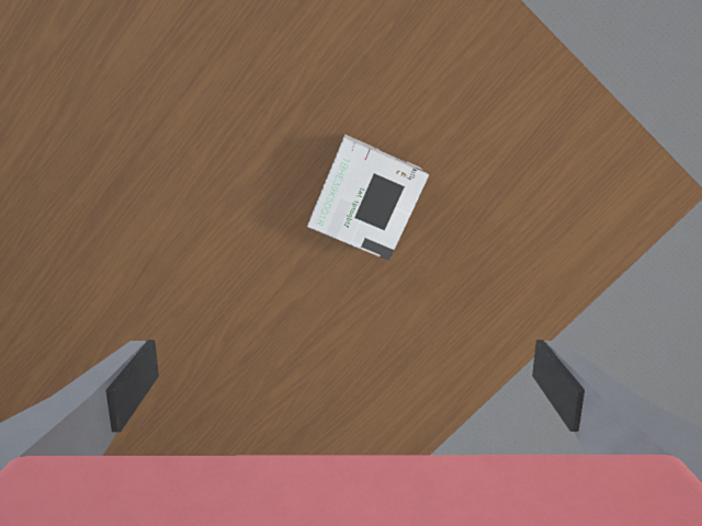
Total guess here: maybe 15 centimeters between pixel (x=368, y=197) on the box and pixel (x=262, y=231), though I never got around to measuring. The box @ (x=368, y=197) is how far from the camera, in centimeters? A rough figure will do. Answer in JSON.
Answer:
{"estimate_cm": 39}
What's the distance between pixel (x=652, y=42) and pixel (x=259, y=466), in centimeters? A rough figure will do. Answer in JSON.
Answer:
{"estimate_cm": 152}
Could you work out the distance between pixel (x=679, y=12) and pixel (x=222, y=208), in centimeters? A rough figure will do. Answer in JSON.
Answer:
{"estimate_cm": 131}
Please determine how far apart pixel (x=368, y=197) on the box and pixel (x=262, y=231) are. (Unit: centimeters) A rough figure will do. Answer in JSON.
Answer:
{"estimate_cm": 11}
